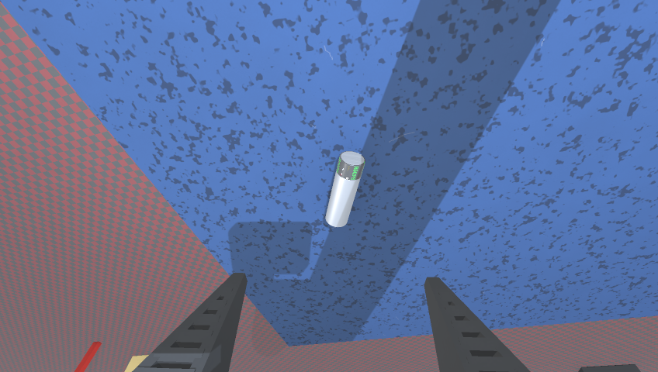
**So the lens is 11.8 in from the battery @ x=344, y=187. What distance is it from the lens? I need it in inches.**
11.8

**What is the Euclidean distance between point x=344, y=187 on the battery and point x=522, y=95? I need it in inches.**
7.3

